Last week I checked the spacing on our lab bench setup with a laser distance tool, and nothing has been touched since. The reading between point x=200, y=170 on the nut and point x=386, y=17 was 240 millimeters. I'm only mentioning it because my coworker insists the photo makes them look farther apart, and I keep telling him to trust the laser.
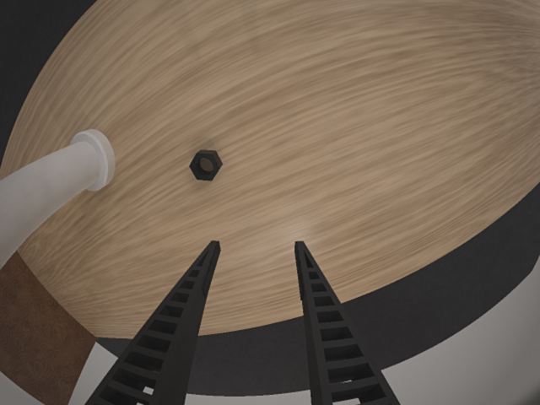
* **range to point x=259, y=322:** 318 millimeters.
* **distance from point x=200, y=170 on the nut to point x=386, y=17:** 240 millimeters.
